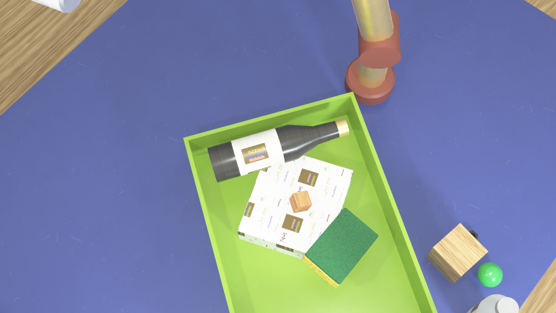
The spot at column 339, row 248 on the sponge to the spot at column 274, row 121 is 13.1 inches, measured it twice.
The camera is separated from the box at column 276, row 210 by 57.9 inches.
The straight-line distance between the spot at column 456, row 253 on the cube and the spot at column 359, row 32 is 20.1 inches.
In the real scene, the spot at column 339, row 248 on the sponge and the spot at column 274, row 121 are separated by 13.1 inches, point to point.
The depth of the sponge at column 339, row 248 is 54.9 inches.
